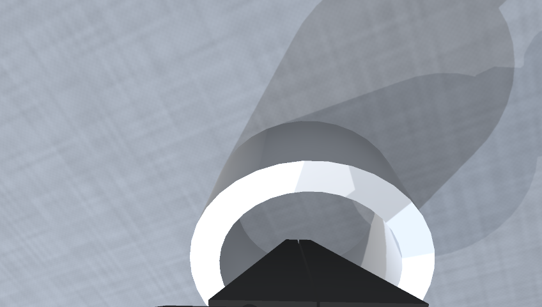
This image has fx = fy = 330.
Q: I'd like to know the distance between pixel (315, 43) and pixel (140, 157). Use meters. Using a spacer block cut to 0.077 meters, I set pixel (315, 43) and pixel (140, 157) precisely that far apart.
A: 0.077 meters
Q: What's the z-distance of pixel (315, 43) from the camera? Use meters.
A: 0.107 meters
